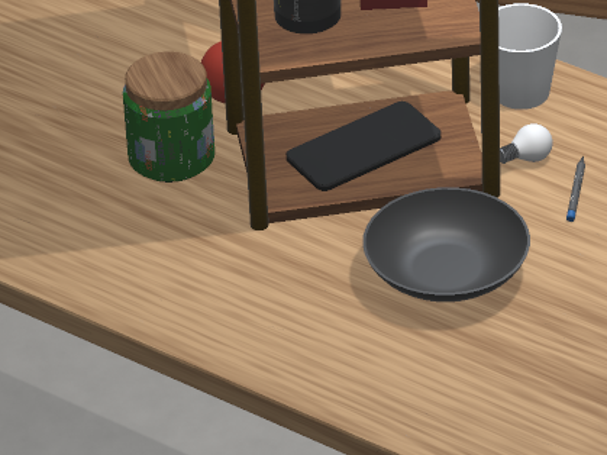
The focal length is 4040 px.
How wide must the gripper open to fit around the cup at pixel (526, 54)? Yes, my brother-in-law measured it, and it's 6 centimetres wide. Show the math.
Actual size ≈ 6.0 cm, as given
No estimate is needed, so the answer is 6.0 cm.
